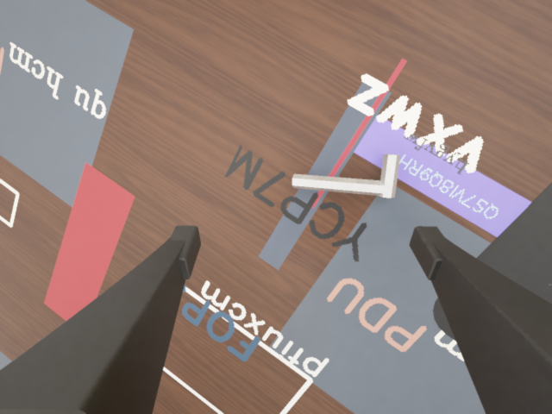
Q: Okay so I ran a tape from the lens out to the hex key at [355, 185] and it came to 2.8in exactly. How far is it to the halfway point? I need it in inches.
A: 1.4in
